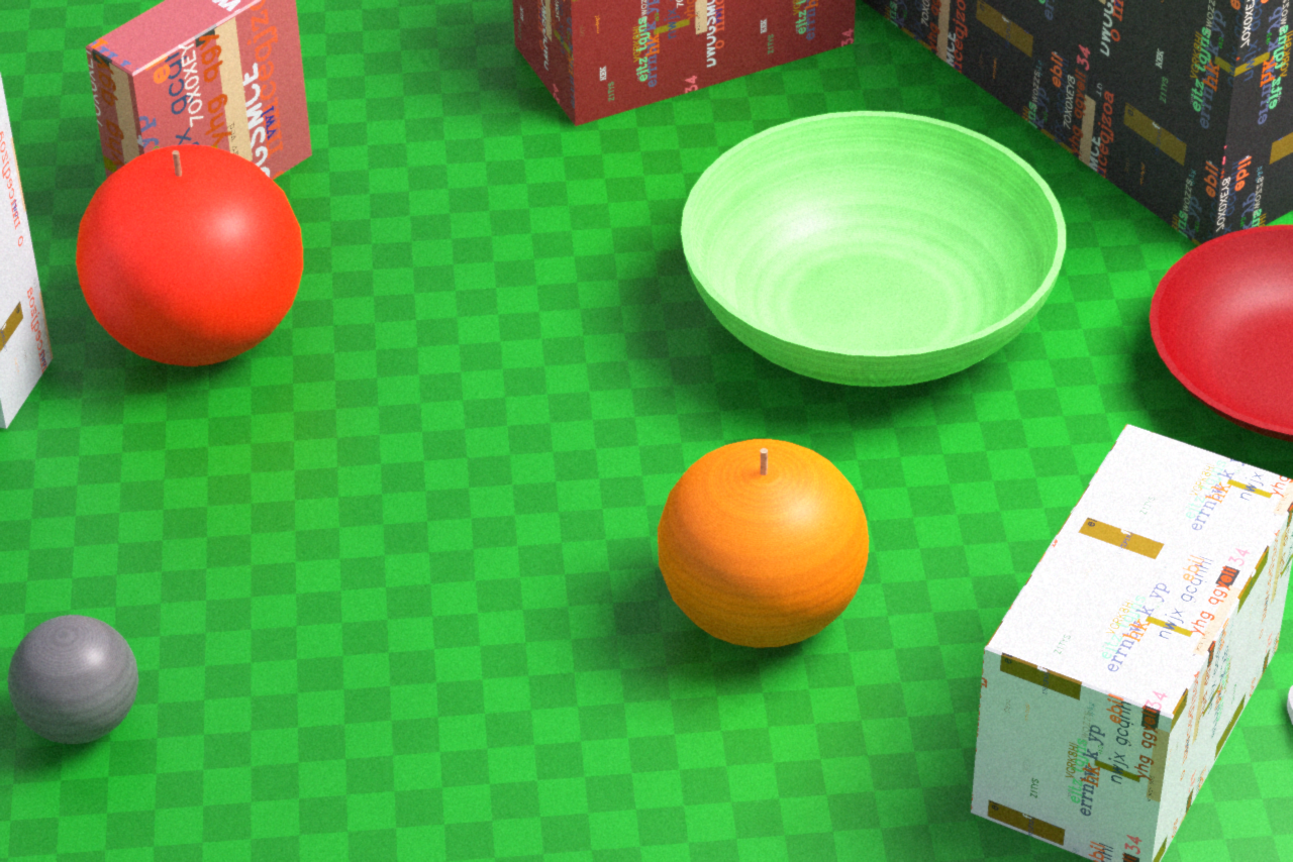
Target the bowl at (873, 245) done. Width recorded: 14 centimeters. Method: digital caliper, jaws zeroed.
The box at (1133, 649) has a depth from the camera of 101.3 centimeters.
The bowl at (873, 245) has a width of 14 centimeters.
